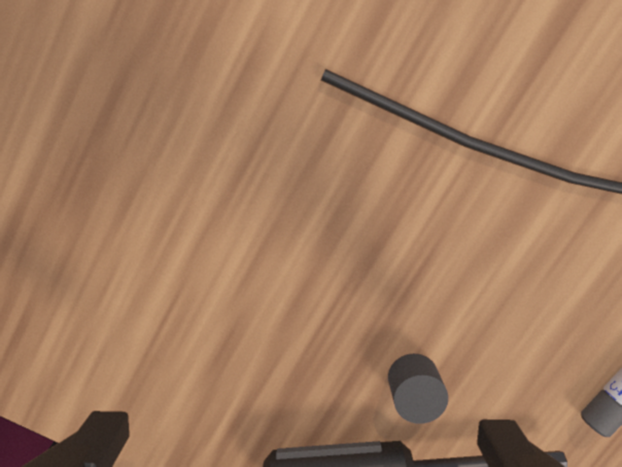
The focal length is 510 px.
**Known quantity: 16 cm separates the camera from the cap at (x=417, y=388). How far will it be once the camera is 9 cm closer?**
7 cm

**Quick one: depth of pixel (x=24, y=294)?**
Approx. 16.9 cm

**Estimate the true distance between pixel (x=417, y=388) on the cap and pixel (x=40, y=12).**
Approx. 15.7 cm

